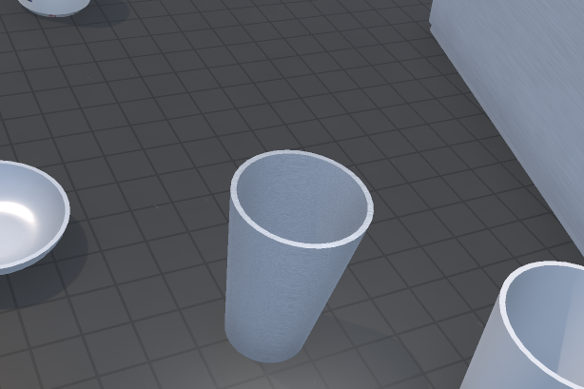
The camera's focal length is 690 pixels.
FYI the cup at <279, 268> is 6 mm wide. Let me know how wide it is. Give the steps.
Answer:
6 mm can't be right, so I'll go by the picture.
Distance from the camera ≈ 35.3 cm
Edges: (229, 225), (335, 283)
Size in pixels = √((335 − 229)² + (283 − 225)²) = 121 px
True size = distance from the camera × size in pixels / focal length = 35.3 × 121 / 690 = 6.2 cm
